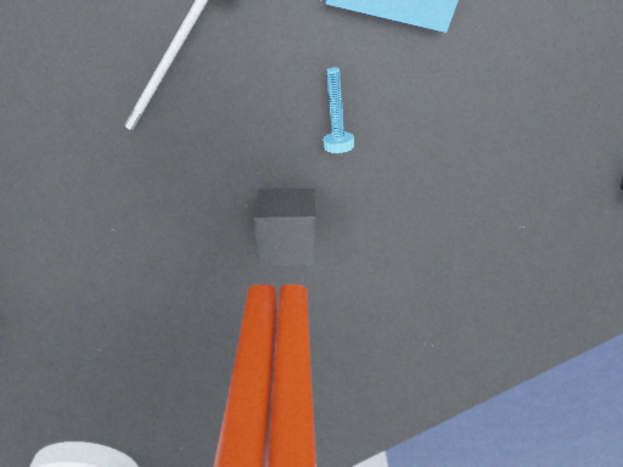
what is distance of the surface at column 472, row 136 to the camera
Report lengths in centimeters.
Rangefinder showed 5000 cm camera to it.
That 5000 cm doesn't fit this picture. I'd estimate 21.8 cm.

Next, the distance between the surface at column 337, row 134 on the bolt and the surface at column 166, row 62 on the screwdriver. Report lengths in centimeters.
approximately 7.9 cm

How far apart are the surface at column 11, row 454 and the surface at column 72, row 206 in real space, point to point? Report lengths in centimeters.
approximately 28 cm

